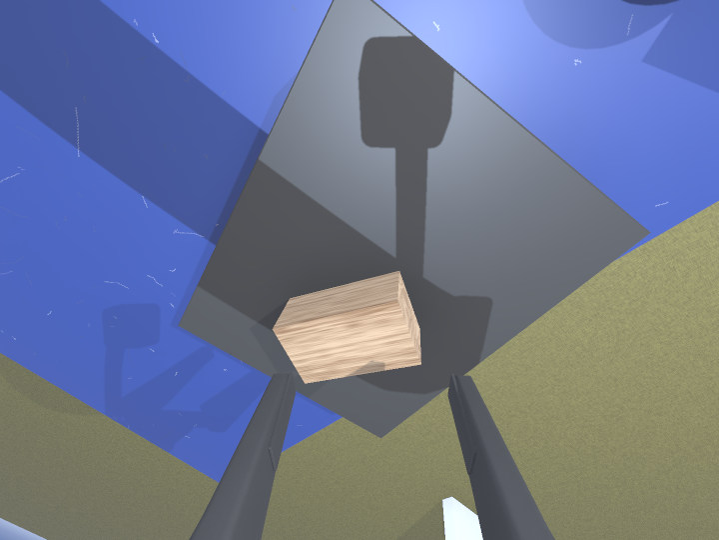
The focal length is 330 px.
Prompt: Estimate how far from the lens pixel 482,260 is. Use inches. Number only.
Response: 7.1

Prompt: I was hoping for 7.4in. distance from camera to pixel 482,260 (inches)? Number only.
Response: 7.1

